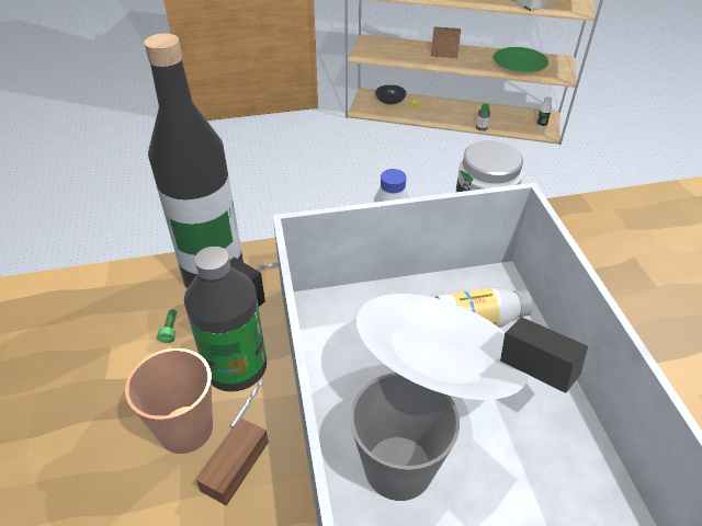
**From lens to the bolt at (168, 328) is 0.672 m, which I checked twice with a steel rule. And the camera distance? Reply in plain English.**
The camera is 0.672 m from the bolt at (168, 328).

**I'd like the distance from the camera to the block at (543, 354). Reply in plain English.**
The depth is 0.532 m.

